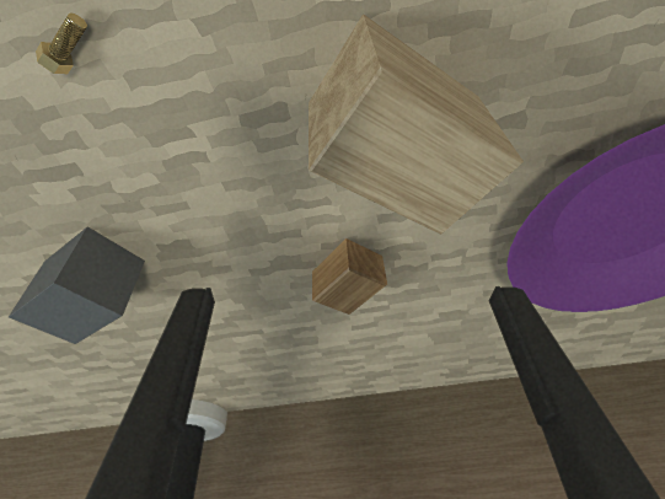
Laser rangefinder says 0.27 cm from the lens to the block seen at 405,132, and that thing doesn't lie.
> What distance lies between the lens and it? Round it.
0.27 cm can't be right. It looks like about 15 cm.
